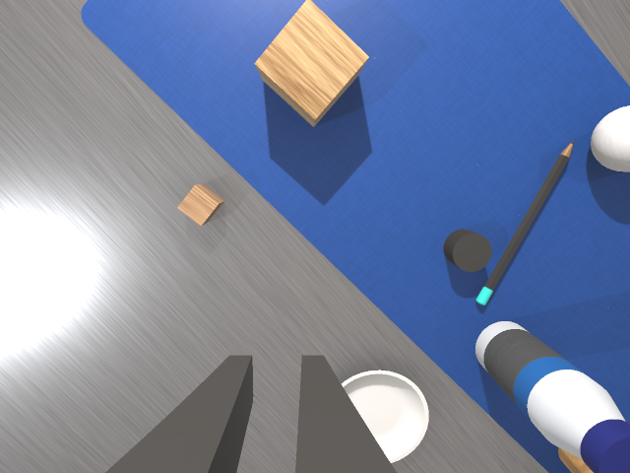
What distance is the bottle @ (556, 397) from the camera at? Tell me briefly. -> Roughly 219 millimeters.
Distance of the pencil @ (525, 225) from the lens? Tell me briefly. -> I'd estimate 286 millimeters.
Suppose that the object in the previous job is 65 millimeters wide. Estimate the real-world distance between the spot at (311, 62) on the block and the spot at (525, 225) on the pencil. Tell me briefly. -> Approximately 187 millimeters.
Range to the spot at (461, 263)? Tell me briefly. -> 278 millimeters from the camera.
